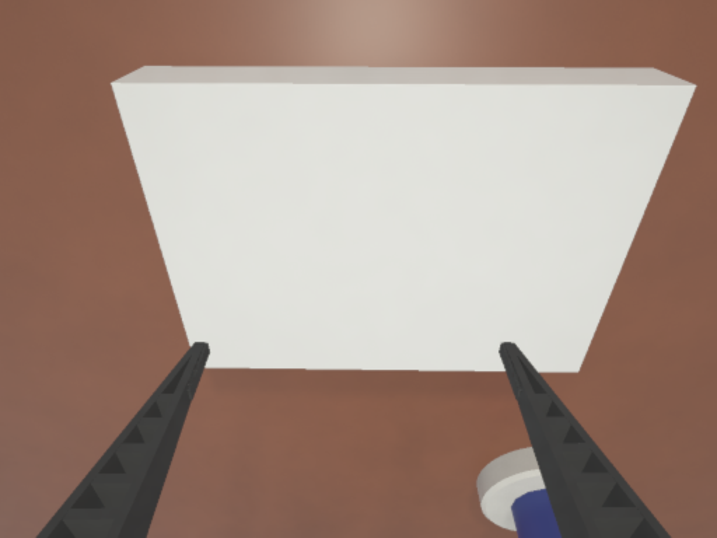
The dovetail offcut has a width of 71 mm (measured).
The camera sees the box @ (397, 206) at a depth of 183 mm.
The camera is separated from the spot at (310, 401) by 301 mm.
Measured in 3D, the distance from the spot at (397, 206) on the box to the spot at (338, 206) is 24 mm.
